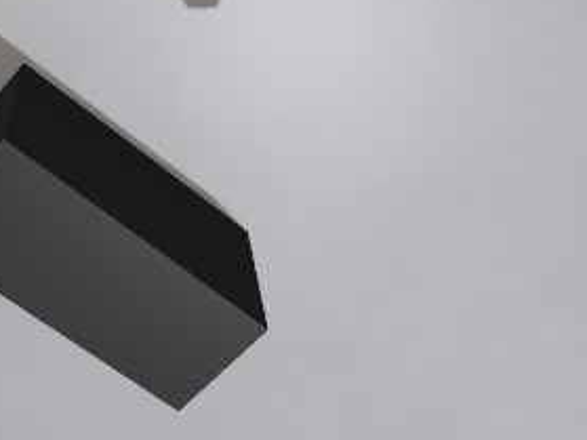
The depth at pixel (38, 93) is 252 millimeters.
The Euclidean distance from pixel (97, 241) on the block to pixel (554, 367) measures 172 millimeters.
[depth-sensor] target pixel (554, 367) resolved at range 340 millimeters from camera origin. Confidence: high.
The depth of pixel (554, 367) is 340 millimeters.
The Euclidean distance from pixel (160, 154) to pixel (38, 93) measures 43 millimeters.
